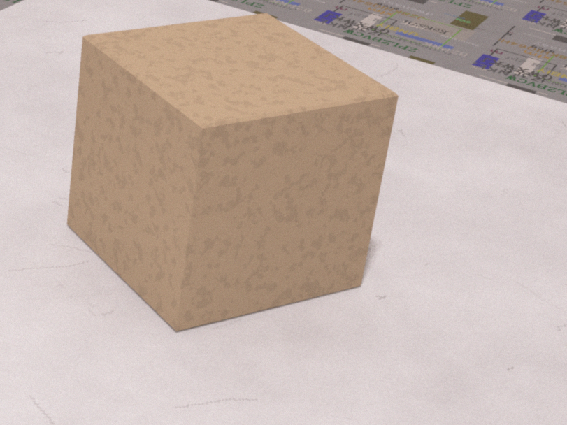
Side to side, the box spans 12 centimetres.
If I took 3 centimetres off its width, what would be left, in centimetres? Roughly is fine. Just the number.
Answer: 9
